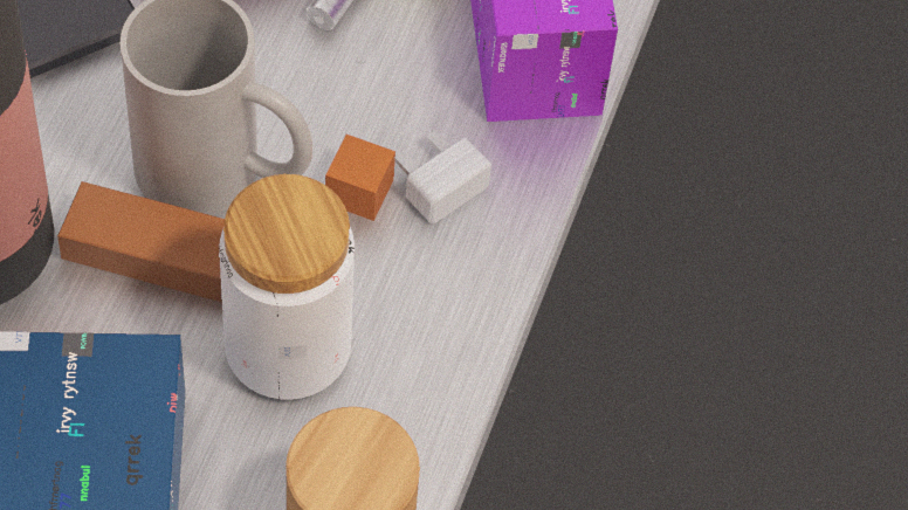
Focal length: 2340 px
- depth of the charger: 1.225 m
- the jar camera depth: 1.08 m
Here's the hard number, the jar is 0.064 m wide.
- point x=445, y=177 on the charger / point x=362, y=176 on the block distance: 0.045 m
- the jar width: 0.064 m
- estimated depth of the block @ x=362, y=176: 1.265 m
